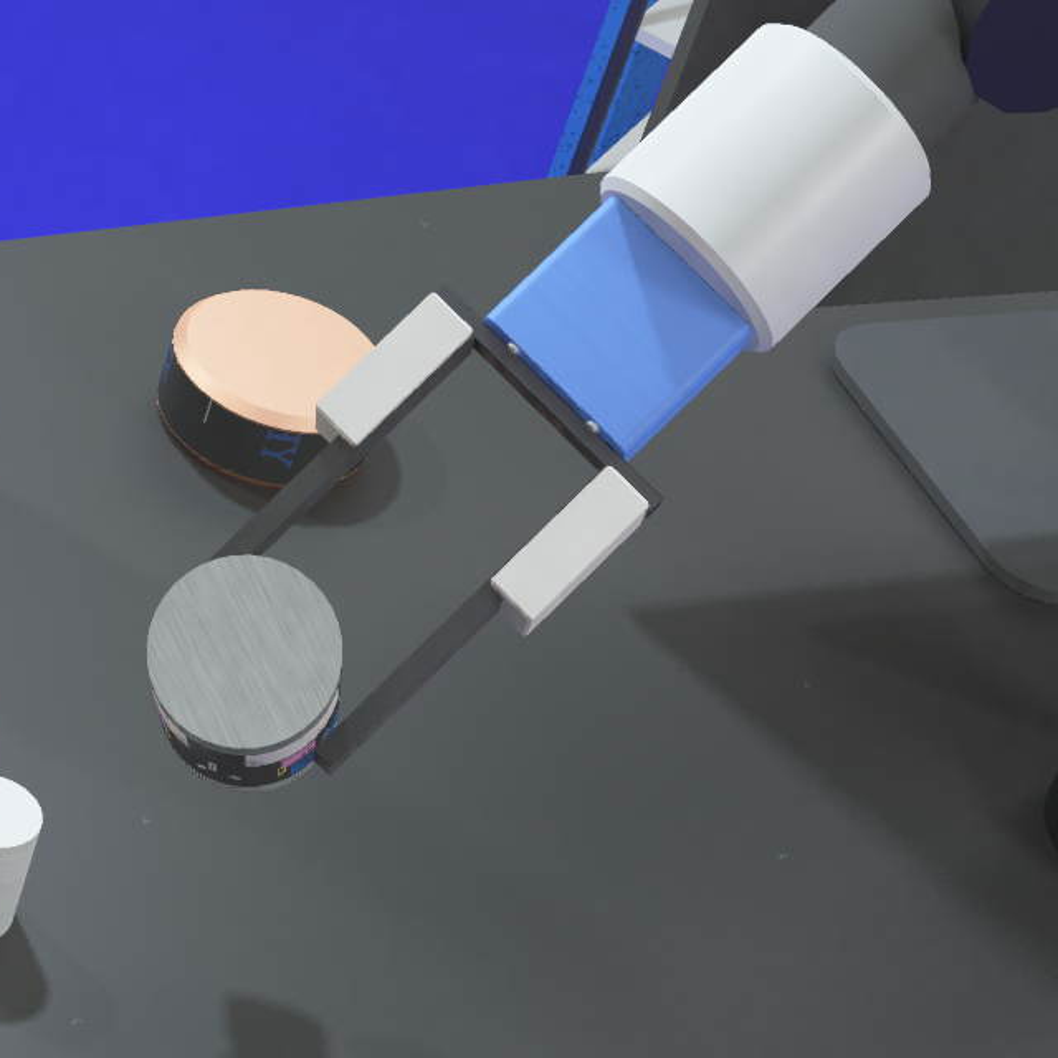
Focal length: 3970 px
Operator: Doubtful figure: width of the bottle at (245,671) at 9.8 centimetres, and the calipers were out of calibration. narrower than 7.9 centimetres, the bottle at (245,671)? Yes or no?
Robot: yes
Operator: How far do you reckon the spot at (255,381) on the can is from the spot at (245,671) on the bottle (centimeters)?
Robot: 37
